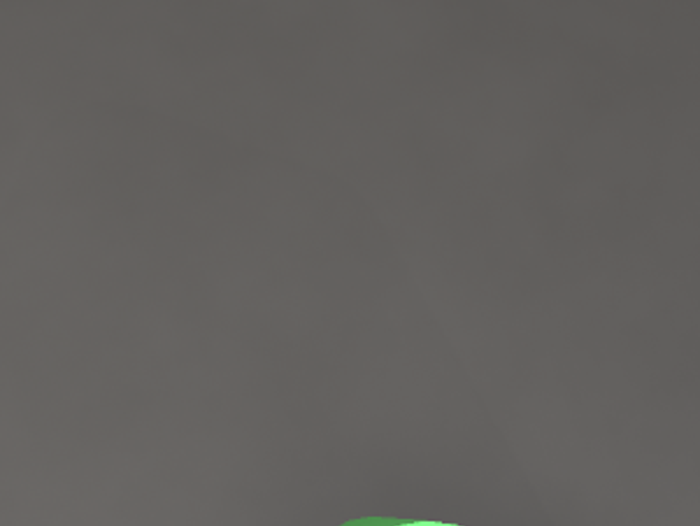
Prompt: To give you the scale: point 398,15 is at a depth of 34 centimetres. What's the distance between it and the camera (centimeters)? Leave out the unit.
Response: 34

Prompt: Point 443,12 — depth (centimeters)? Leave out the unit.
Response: 34.3

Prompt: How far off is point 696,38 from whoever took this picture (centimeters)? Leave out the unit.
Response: 35.8

